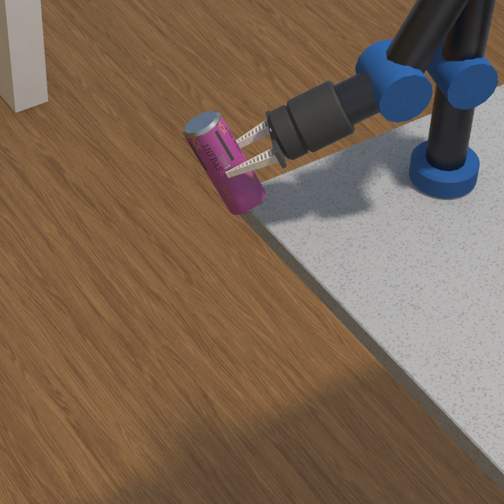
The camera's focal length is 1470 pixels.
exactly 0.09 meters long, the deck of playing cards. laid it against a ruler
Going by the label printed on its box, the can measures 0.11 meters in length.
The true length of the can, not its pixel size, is 0.11 meters.
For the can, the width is 0.04 meters.
